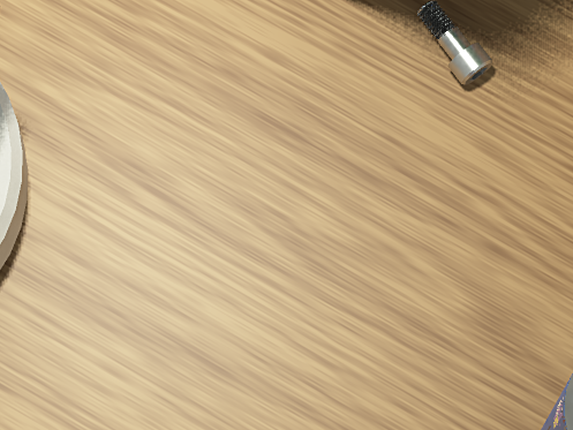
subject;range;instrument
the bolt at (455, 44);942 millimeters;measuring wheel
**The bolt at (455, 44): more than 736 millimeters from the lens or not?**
yep

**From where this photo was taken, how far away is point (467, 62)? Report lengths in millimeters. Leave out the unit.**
938

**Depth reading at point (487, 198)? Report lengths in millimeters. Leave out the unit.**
940

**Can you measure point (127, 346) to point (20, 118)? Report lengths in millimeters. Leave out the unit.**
84

